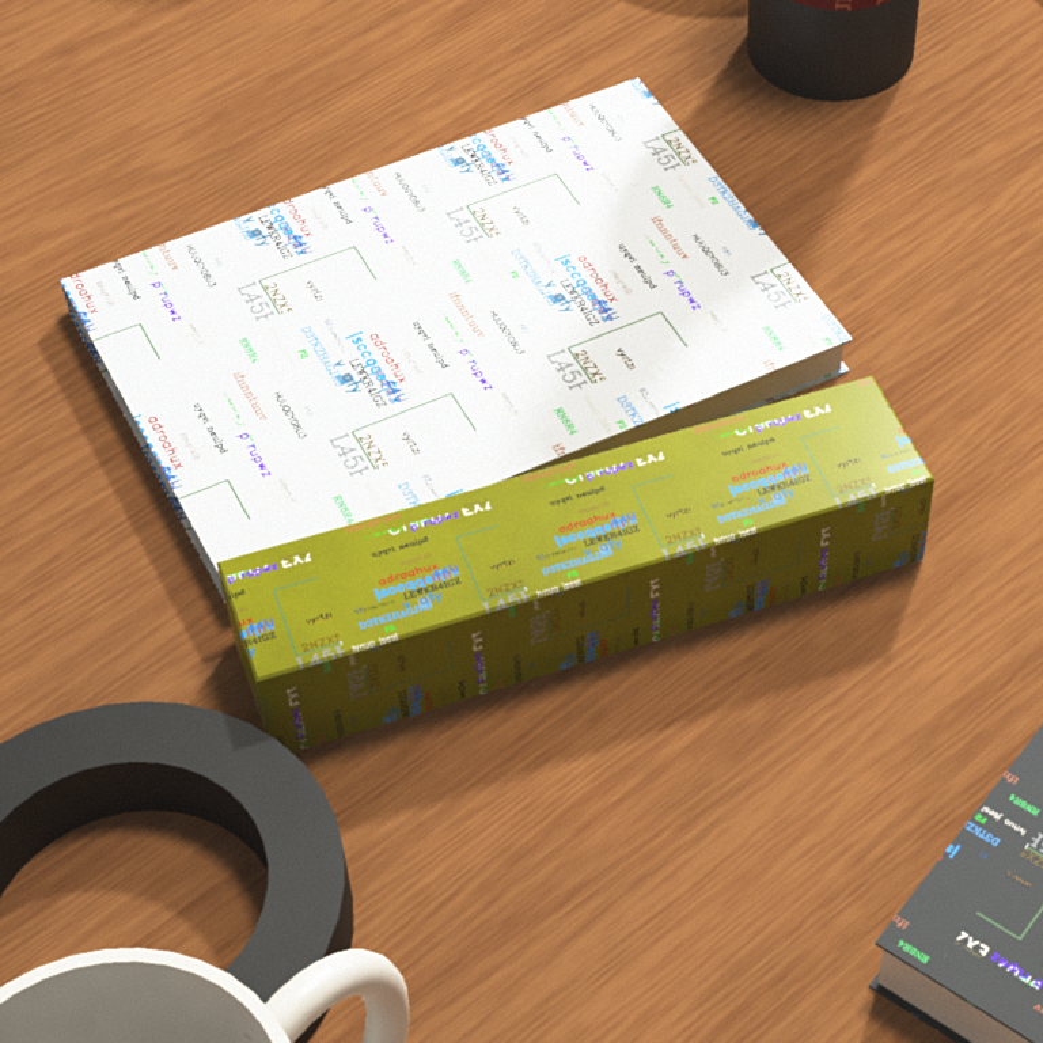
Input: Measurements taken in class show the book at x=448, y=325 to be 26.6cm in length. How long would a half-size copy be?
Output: 13.3cm
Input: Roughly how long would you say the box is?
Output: 25.3cm
